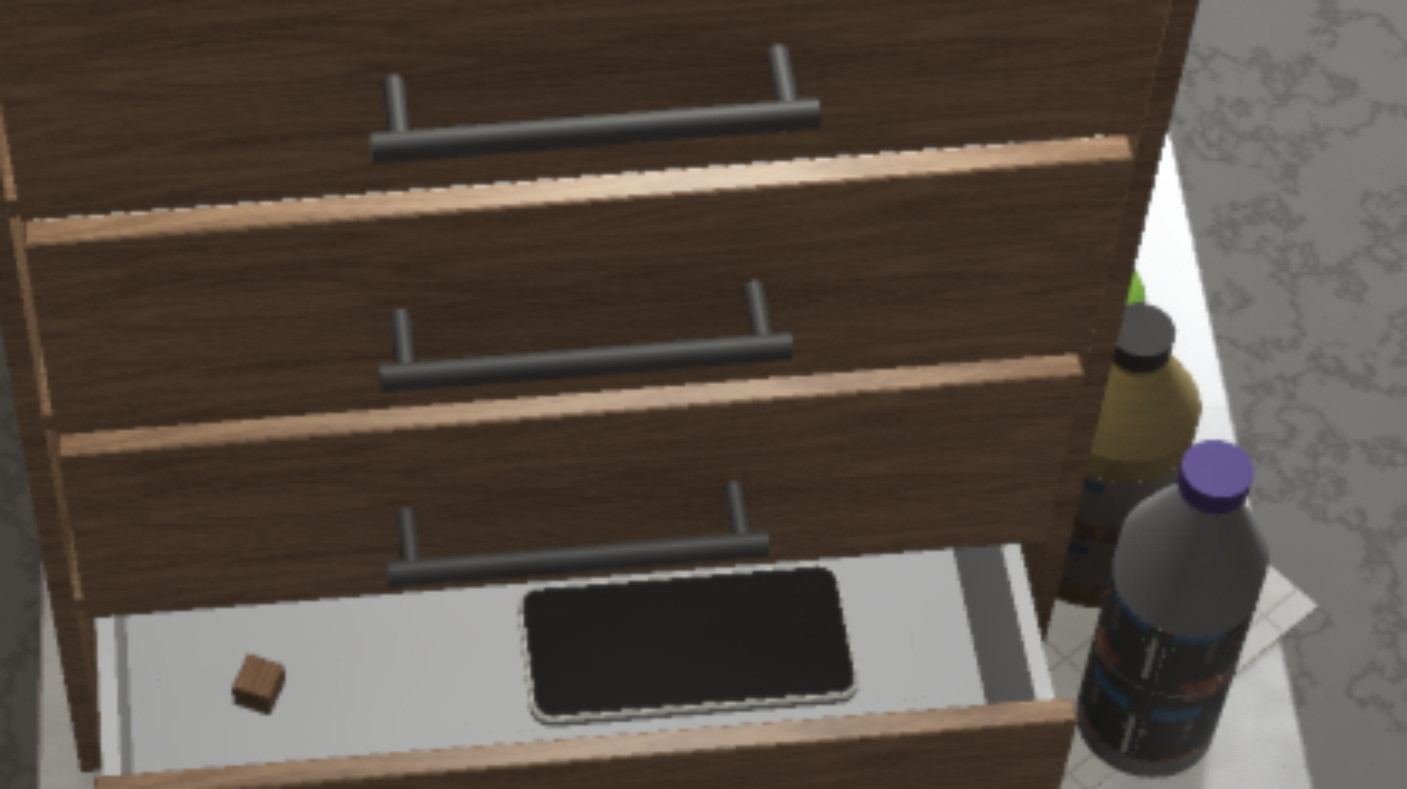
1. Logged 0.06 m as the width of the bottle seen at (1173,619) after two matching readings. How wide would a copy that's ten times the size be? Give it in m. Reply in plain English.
It works out to 0.6 m.
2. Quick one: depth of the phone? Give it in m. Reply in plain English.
That's 1.6 m.
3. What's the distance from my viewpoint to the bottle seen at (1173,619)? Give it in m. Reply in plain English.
1.47 m from the camera.
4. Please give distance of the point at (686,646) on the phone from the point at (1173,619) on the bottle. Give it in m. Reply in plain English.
Straight line: 0.23 m.
